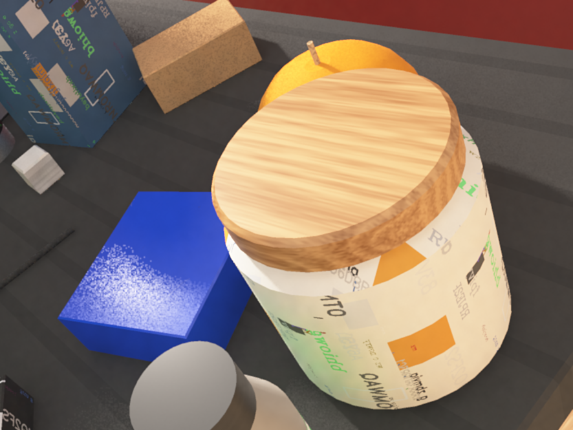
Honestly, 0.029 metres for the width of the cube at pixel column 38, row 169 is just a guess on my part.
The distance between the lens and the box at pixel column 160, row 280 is 0.302 metres.
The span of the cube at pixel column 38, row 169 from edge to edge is 0.023 metres.
